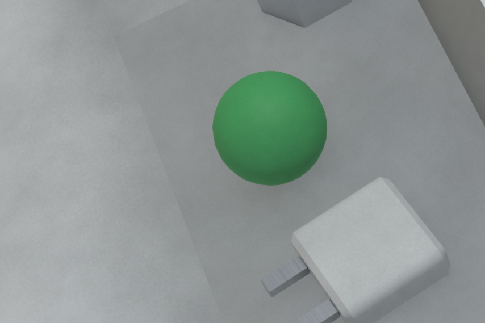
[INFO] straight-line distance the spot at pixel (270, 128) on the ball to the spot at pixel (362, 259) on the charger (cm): 5.8
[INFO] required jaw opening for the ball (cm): 4.2
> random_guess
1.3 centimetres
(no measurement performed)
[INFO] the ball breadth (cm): 4.2
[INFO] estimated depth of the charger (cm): 48.6
